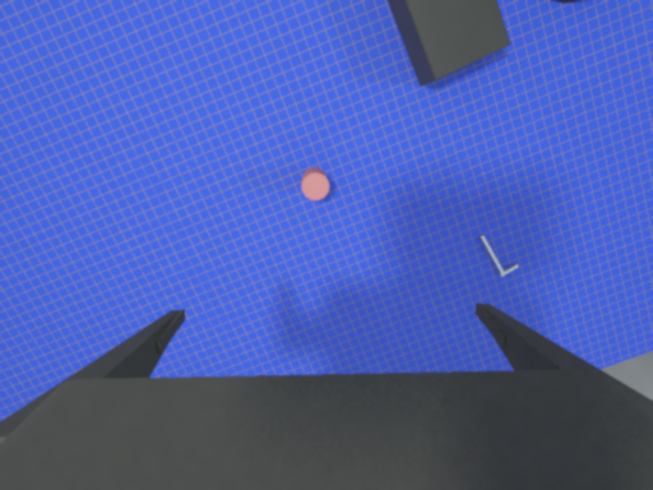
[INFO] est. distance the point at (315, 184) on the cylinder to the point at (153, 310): 183 millimetres
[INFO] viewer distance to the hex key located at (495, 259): 380 millimetres
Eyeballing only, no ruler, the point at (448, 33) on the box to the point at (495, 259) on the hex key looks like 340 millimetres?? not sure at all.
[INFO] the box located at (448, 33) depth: 294 millimetres
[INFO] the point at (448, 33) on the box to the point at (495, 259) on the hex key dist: 184 millimetres
